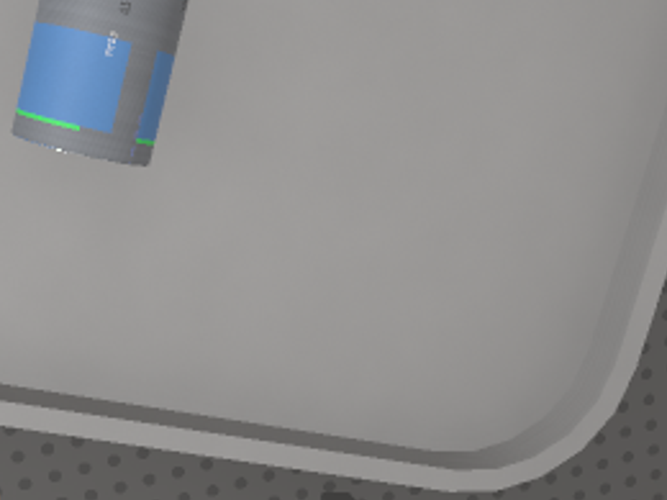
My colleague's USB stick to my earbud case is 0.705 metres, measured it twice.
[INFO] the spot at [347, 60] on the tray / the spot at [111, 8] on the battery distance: 0.073 metres
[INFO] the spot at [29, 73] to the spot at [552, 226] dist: 0.151 metres
